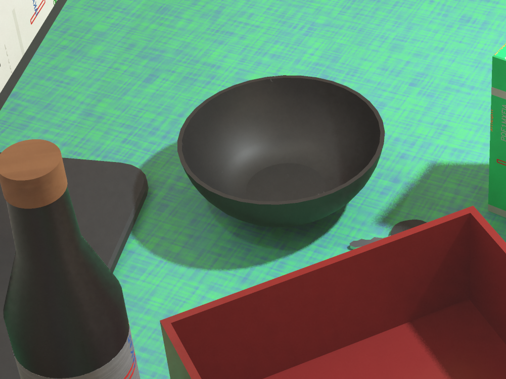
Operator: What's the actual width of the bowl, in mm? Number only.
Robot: 136
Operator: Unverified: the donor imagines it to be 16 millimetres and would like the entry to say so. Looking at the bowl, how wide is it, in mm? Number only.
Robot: 136
